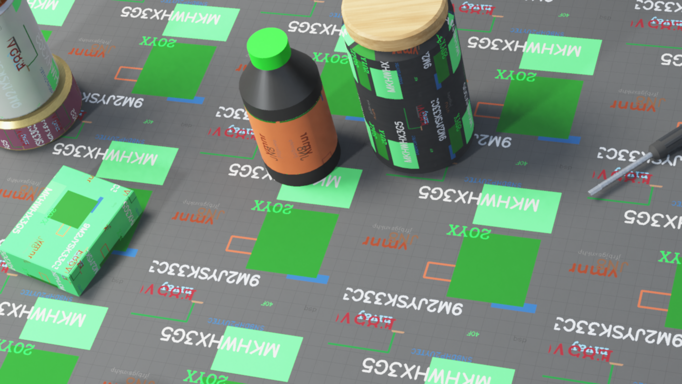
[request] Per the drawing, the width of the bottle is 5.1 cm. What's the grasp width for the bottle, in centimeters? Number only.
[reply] 5.1
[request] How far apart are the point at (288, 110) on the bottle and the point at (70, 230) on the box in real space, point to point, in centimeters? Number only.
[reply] 16.7
